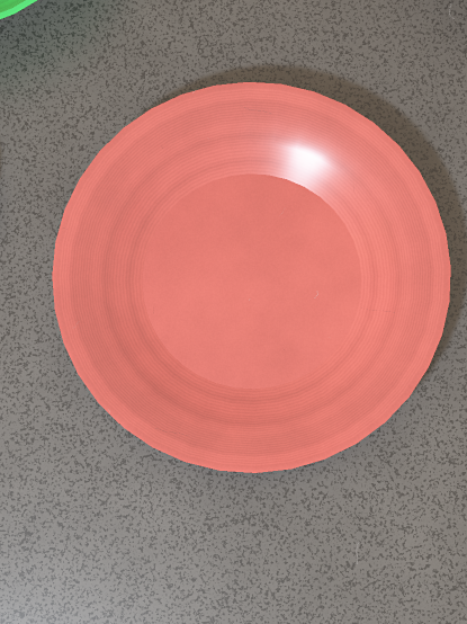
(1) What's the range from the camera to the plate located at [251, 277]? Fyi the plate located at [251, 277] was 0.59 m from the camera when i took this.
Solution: 0.59 m
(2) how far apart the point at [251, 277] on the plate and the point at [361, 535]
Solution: ~0.133 m
